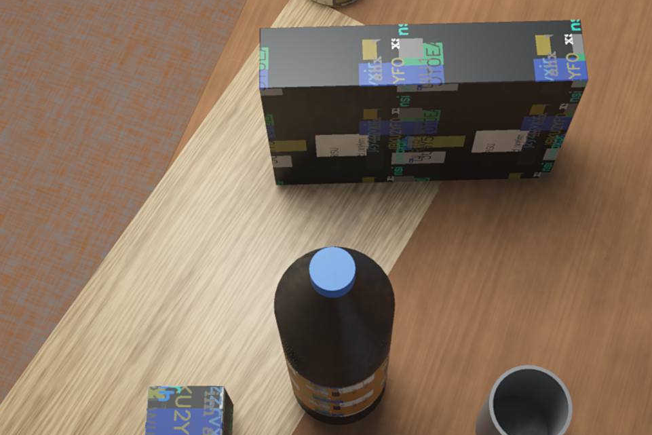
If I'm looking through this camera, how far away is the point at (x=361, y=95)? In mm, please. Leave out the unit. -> 889
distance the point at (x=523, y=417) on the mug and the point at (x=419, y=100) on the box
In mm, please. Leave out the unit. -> 306
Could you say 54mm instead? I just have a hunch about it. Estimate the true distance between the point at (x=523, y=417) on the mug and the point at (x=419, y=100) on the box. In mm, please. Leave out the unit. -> 306
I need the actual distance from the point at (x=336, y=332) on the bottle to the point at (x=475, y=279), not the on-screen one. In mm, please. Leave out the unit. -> 316
